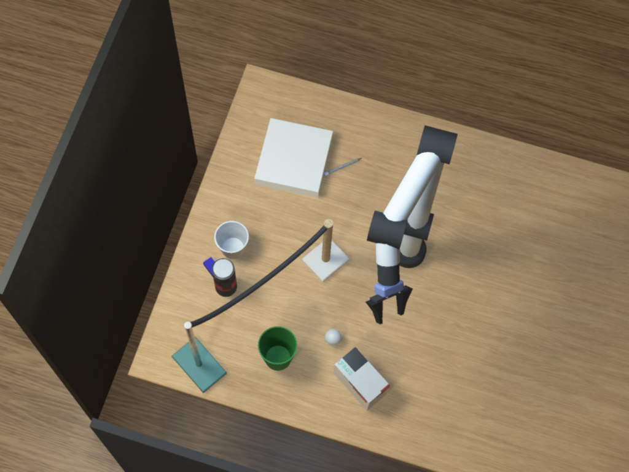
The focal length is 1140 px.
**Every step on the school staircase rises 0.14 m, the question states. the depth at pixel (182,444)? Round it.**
3.4 m

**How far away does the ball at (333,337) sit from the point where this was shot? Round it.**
2.7 m

